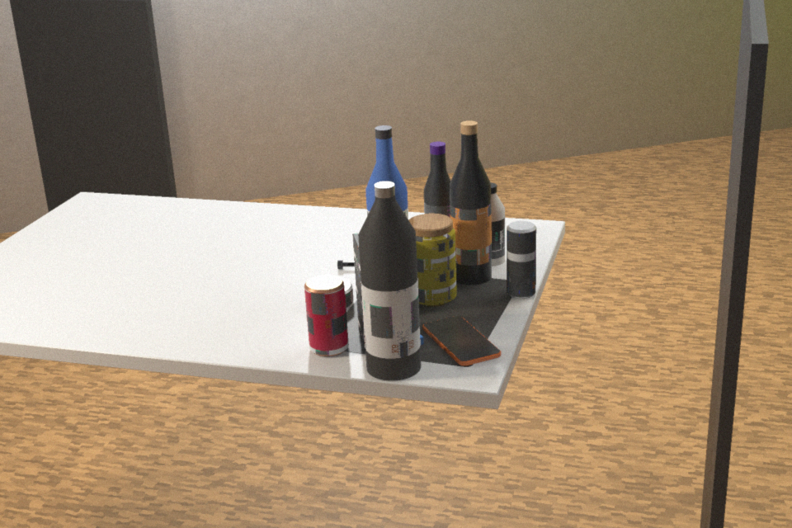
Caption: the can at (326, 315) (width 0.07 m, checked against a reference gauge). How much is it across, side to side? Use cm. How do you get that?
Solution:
Real size = 7.0 cm (given)
Answer: 7.0 cm
